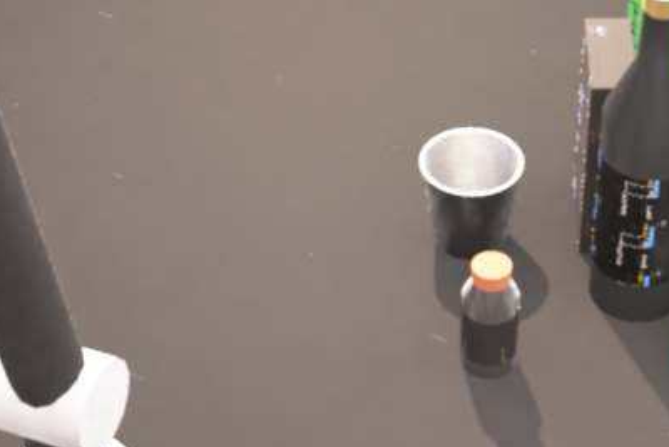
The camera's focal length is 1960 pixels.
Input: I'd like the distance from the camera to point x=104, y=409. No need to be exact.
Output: 1.4 m.
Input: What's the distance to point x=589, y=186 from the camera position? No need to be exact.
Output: 1.6 m.
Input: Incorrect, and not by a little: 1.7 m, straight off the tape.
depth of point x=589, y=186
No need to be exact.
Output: 1.7 m.
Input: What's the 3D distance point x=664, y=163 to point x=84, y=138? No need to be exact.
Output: 0.6 m.
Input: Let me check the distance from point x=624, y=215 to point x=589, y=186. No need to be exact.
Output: 0.1 m.
